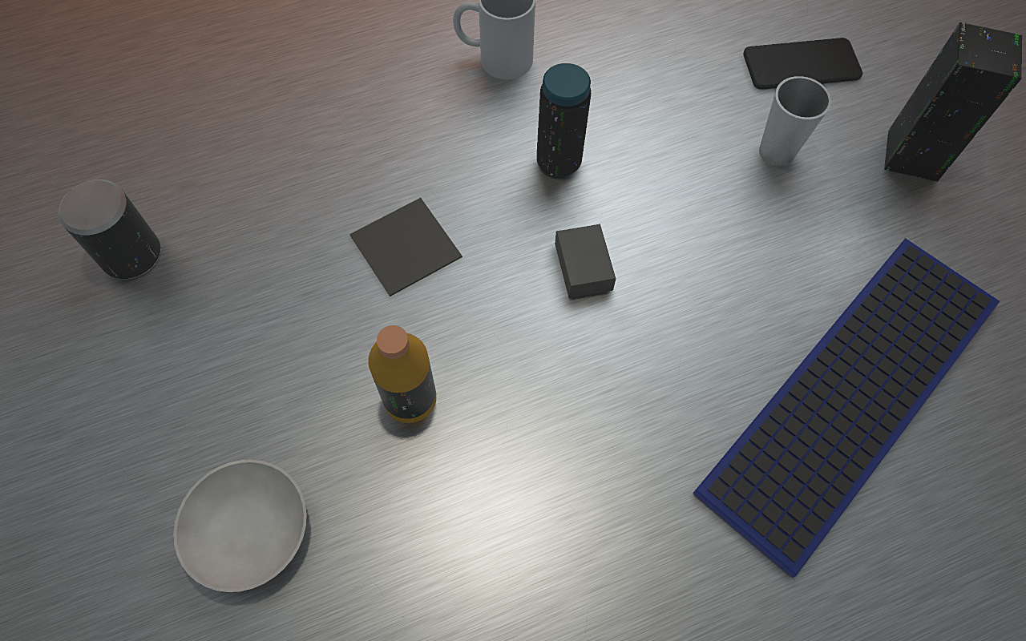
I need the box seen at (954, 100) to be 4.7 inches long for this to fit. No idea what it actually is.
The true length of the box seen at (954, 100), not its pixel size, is 7.8 inches.
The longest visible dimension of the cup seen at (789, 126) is 4.4 inches.
